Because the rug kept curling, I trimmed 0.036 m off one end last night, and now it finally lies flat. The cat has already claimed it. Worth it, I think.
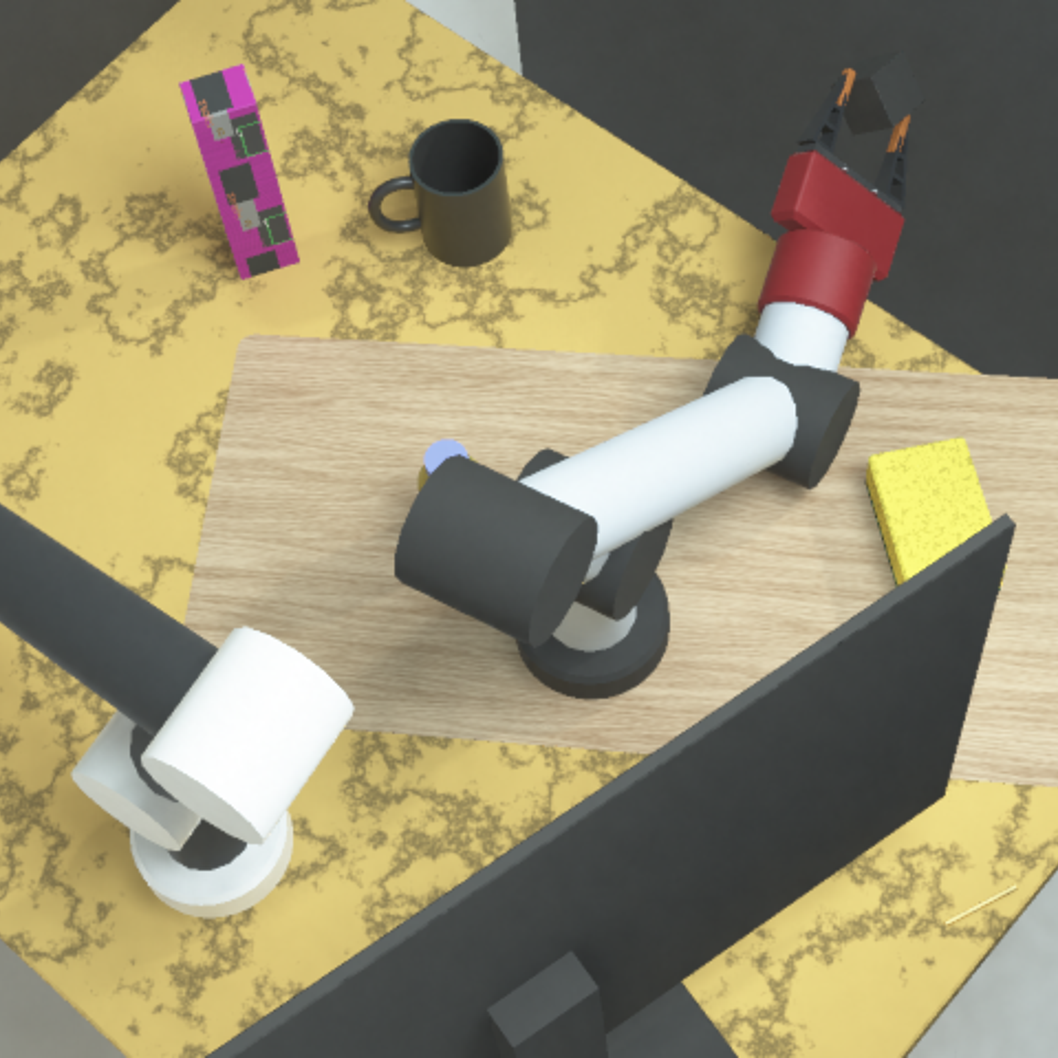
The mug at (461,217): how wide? 0.09 m
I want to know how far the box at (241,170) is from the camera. 1.67 m
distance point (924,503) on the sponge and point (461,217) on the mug 0.4 m
